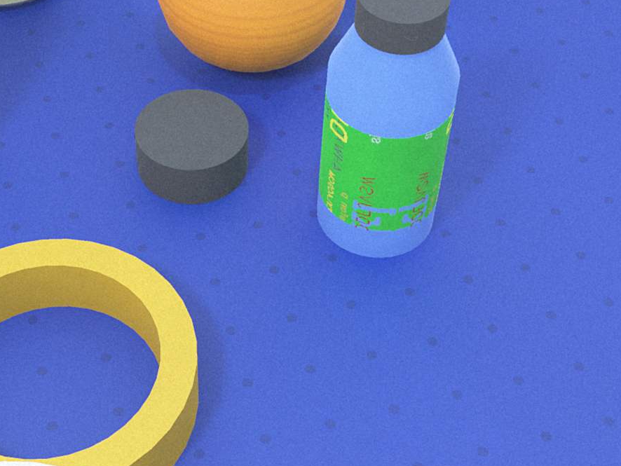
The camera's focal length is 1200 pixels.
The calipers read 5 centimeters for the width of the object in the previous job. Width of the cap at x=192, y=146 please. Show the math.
Depth ≈ 46.3 cm
Endpoints: (136, 146), (247, 146)
Apparent span = 247 − 136 = 111 px
Physical span = depth × apparent span / focal length = 46.3 × 111 / 1200 = 4.3 cm
